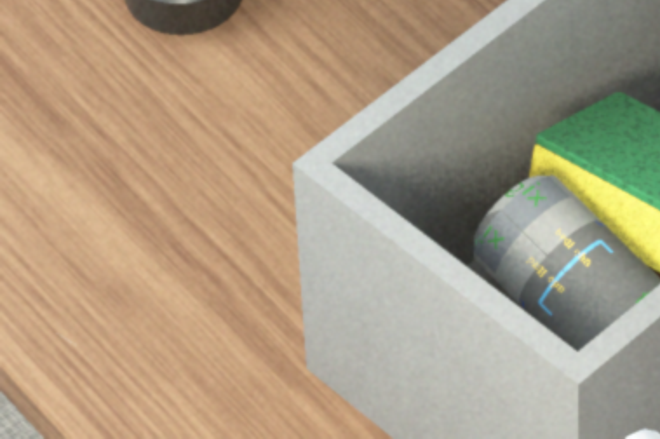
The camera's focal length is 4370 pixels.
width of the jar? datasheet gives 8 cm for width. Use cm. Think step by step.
True size ≈ 8.0 cm (your figure)
Answer: 8.0 cm
